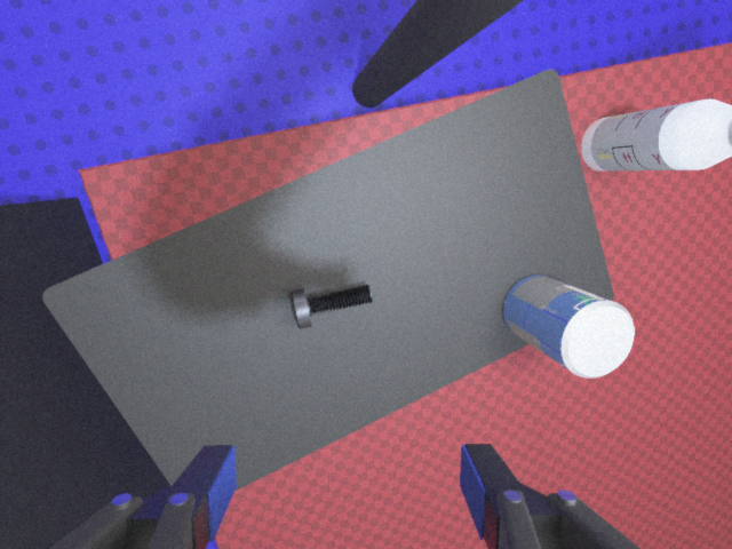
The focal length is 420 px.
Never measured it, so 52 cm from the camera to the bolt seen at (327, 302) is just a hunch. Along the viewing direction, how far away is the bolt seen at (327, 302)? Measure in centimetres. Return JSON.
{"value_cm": 40.8}
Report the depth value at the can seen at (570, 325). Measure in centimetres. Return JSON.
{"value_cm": 37}
